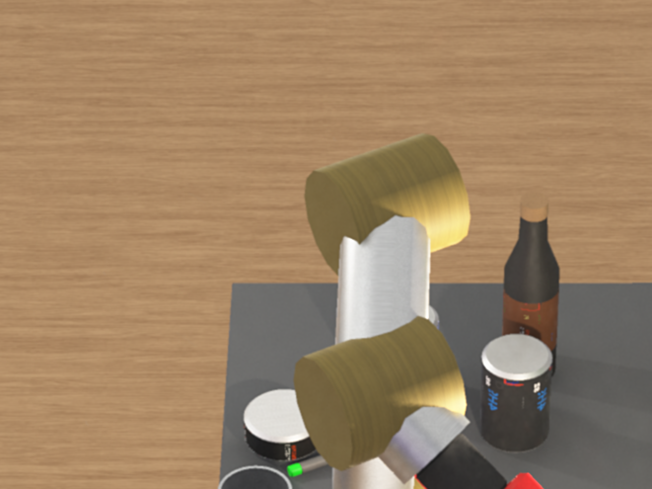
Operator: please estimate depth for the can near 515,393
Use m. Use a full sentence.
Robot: The distance from the camera to the can near 515,393 is 3.15 m.
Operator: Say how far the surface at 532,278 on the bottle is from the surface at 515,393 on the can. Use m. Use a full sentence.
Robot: A straight line from the surface at 532,278 on the bottle to the surface at 515,393 on the can would be 0.13 m long.
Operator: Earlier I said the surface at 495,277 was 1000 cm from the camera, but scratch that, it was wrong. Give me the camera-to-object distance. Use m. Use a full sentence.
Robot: Relative to the camera, the surface at 495,277 sits at a depth of 4.9 m.
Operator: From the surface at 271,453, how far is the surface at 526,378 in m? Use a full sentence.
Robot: From the surface at 271,453 to the surface at 526,378 it is 0.28 m.
